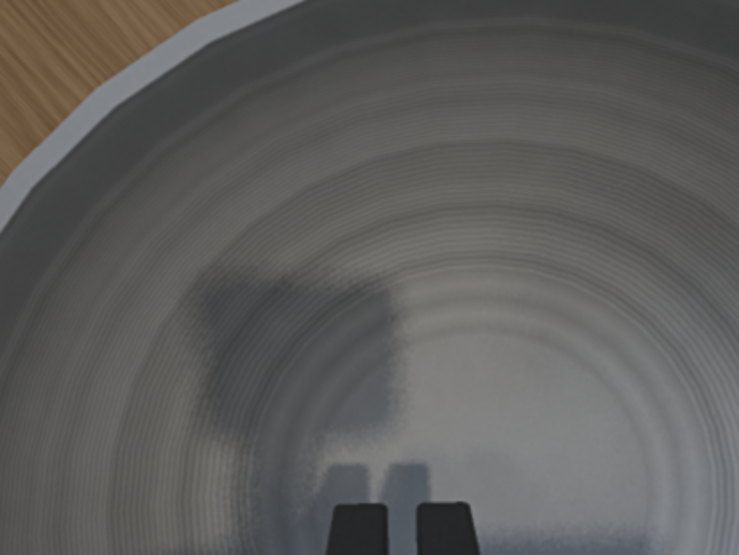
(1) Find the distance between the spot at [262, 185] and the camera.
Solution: Somewhere near 10 cm.
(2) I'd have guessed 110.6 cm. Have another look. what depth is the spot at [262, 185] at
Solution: Somewhere near 10 cm.
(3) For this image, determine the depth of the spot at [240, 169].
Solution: It's 9.7 cm away.
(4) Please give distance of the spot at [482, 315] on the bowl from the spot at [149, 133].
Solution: I'd say 6.8 cm.
